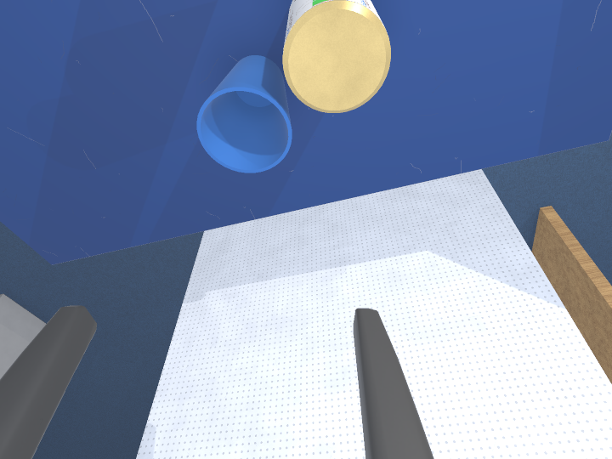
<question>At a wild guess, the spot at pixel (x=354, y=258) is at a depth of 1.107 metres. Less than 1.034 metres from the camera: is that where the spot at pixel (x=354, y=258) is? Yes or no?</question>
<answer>Yes</answer>
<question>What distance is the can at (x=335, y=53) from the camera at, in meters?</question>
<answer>Around 0.243 metres</answer>
